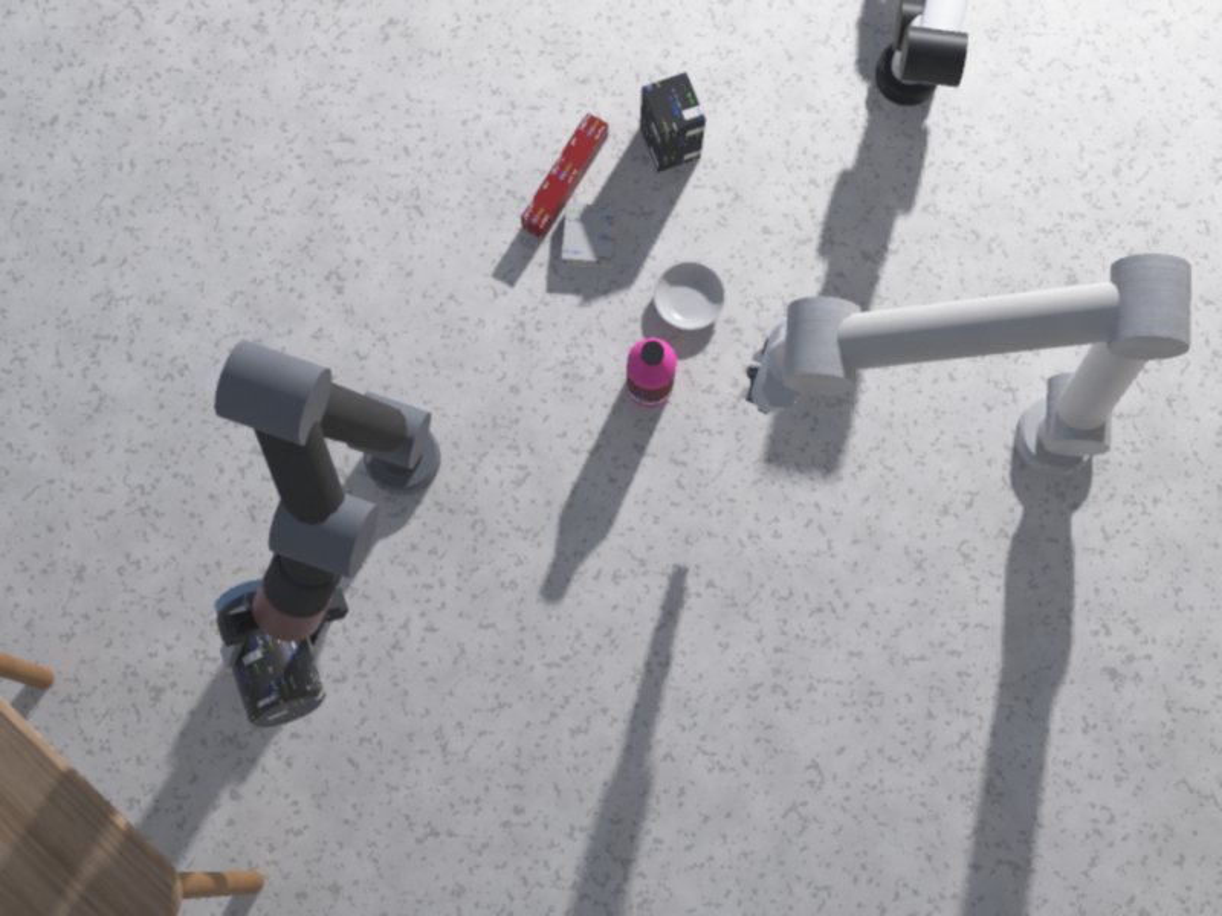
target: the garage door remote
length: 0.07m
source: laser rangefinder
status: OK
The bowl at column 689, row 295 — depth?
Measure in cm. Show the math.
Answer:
Physical span ≈ 9.6 cm
Endpoints: (659, 279), (722, 311)
Apparent span = √((722 - 659)² + (311 - 279)²) = 71 px
Focal length ≈ 1680 px
Depth = focal length × physical span / apparent span = 1680 × 9.6 / 71 = 227.2 cm
